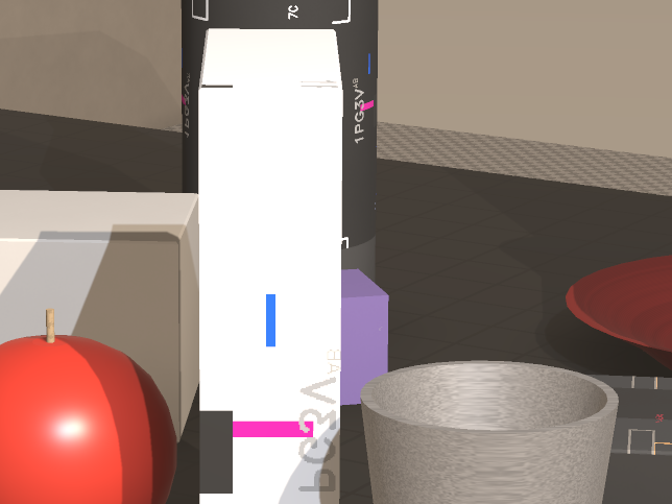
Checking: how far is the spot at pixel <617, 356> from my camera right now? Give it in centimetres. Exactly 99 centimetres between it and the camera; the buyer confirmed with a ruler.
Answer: The depth is 99 centimetres.
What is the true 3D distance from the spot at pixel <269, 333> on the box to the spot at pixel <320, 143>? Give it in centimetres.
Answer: It comes to 4.7 centimetres.
